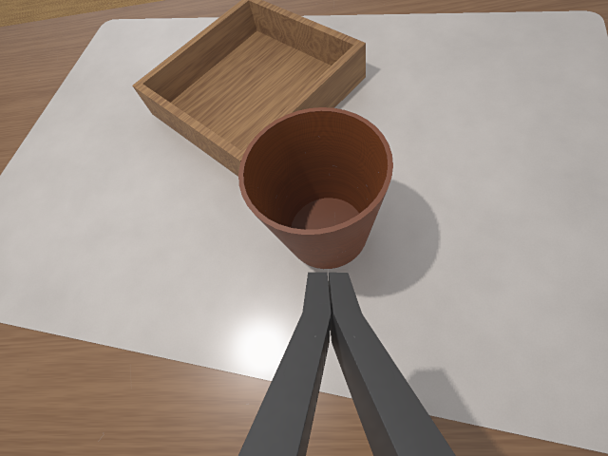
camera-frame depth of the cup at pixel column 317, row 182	28.4 cm
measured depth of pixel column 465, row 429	21.7 cm
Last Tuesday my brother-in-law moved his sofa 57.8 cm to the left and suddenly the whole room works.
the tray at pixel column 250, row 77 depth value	38.1 cm
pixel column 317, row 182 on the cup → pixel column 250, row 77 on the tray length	17.1 cm
